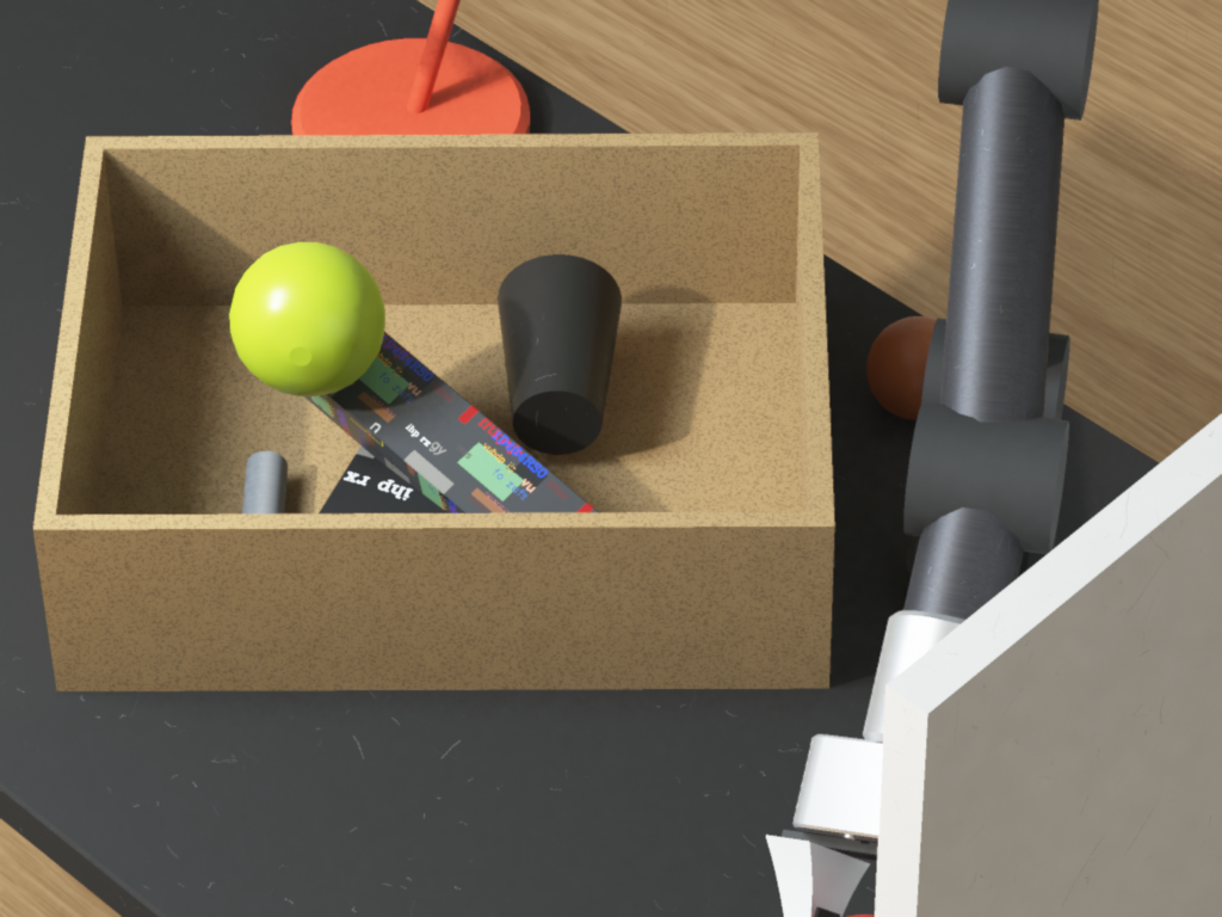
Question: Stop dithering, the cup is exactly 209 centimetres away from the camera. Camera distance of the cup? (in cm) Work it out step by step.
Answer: Distance from the camera ≈ 209.0 cm, as given
So the depth is 209.0 cm.
